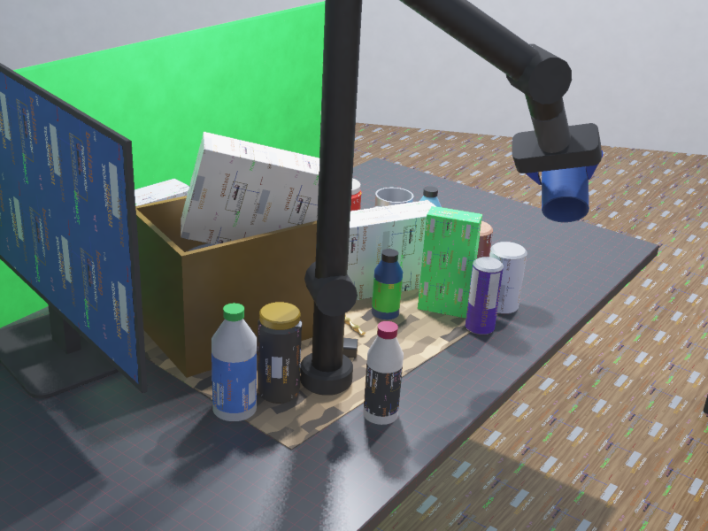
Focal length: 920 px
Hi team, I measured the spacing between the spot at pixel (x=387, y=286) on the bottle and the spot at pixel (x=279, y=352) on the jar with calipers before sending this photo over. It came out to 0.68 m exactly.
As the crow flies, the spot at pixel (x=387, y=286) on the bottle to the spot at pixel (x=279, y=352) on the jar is 0.68 m.
